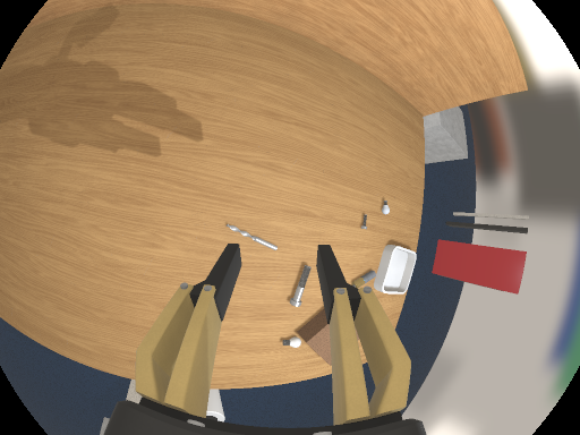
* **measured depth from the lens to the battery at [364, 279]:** 47 cm
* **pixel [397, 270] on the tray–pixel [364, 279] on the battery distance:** 16.1 cm
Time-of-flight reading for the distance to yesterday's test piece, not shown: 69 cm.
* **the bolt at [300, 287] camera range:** 40 cm
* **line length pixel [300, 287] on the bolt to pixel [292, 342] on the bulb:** 14 cm
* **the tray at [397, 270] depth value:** 54.7 cm
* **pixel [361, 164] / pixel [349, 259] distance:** 23.7 cm
